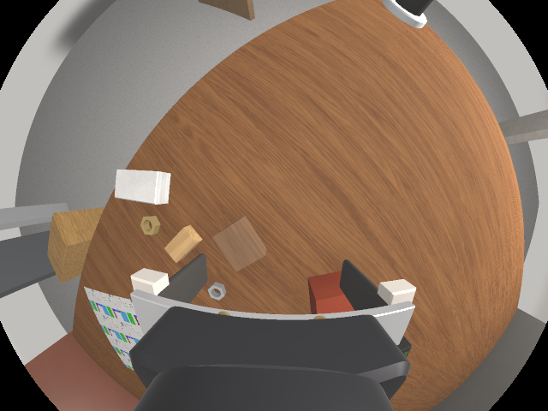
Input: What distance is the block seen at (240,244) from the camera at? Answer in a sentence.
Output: The depth is 0.148 m.
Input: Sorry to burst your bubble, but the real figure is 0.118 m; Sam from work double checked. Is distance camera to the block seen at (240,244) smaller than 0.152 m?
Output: Yes
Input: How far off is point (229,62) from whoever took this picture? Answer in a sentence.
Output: It's 0.127 m away.
